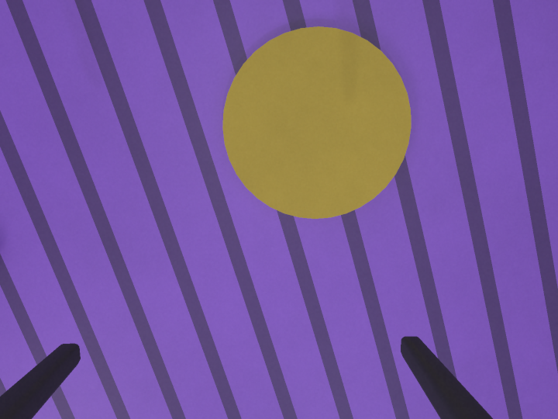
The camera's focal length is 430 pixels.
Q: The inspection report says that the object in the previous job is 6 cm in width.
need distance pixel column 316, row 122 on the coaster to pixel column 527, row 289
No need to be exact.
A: My estimate is 14 cm.
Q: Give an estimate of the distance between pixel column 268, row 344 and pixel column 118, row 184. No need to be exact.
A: I'd say 11 cm.
